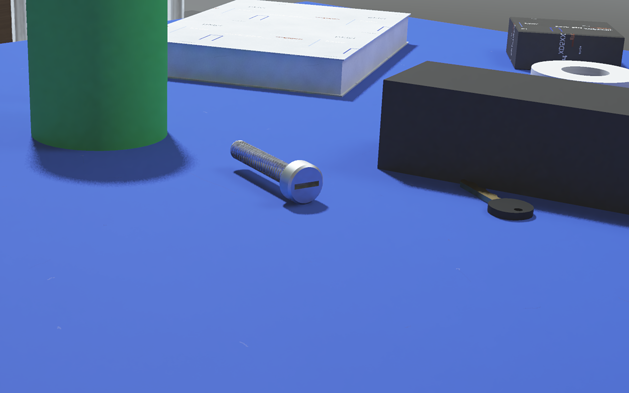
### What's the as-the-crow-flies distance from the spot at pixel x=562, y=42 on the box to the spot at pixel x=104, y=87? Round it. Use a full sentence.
As the crow flies, the spot at pixel x=562, y=42 on the box to the spot at pixel x=104, y=87 is 0.39 m.

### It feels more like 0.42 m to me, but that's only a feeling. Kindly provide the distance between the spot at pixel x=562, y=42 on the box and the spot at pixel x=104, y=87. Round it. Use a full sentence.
The segment joining the spot at pixel x=562, y=42 on the box and the spot at pixel x=104, y=87 has a length of 0.39 m.

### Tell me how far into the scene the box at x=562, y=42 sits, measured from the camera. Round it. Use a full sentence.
The depth at the box at x=562, y=42 is 0.79 m.

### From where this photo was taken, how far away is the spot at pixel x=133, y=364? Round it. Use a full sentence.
Seen from the camera, the spot at pixel x=133, y=364 lies at a depth of 0.33 m.

